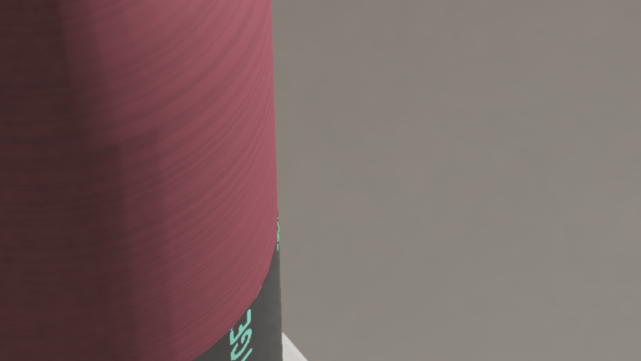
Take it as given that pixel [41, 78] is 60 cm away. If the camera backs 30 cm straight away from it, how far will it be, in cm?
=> 90 cm.
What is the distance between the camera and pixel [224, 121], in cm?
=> Approximately 62.7 cm.
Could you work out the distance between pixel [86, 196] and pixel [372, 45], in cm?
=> Approximately 121.6 cm.
